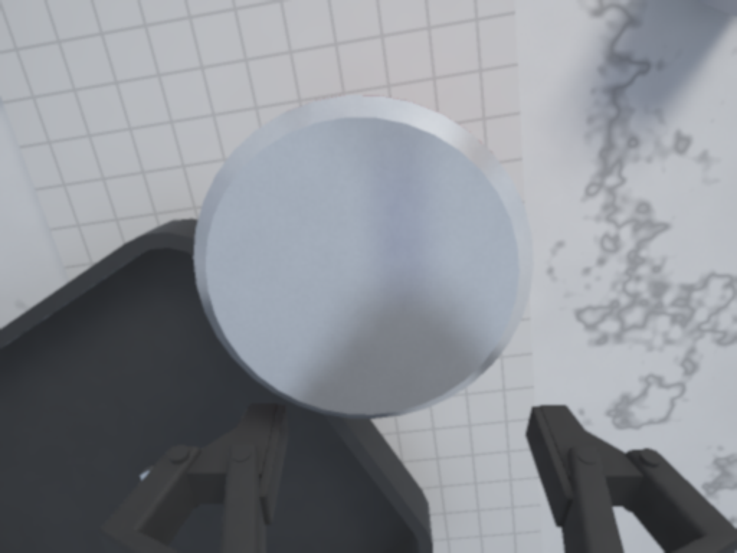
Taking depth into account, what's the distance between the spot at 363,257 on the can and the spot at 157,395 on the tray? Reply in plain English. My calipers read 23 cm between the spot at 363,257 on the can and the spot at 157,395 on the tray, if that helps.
As the crow flies, the spot at 363,257 on the can to the spot at 157,395 on the tray is 23 cm.

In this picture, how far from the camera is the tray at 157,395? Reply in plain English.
The distance from the camera to the tray at 157,395 is 30 cm.

